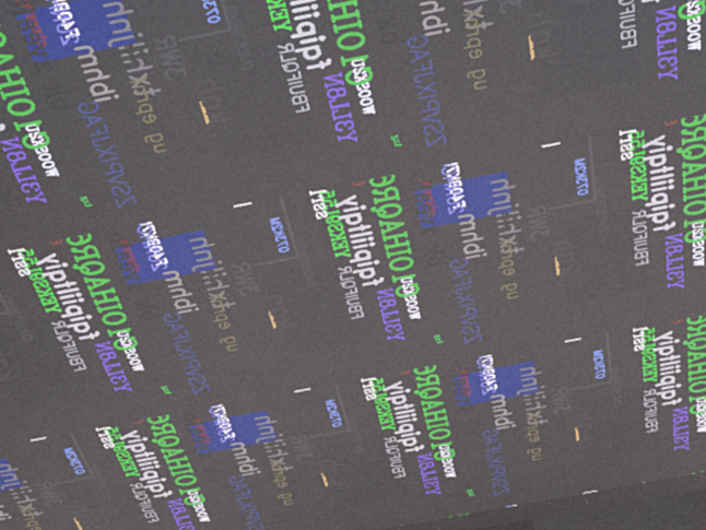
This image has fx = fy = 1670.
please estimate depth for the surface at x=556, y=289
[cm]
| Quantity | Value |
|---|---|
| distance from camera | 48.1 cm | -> 48.1
